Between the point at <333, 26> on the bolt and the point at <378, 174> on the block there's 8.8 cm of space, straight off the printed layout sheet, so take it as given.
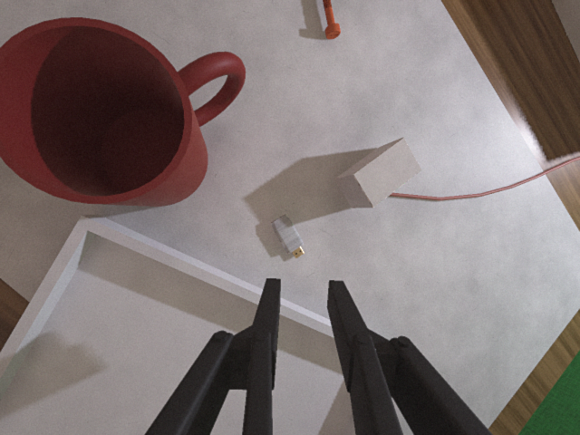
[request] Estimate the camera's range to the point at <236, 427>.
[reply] 14.3 cm
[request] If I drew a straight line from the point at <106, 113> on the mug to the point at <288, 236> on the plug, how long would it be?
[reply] 10.4 cm
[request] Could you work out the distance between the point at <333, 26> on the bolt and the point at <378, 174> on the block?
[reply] 8.8 cm
